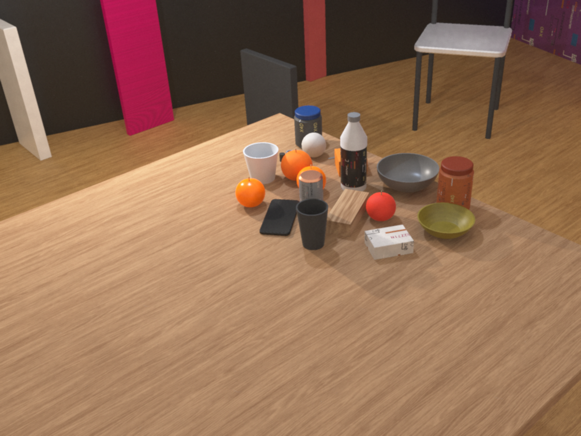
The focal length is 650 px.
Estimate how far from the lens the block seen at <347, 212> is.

1.5 m

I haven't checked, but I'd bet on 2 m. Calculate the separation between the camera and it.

1.5 m

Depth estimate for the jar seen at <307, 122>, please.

1.8 m

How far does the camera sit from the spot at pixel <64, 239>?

1.5 m

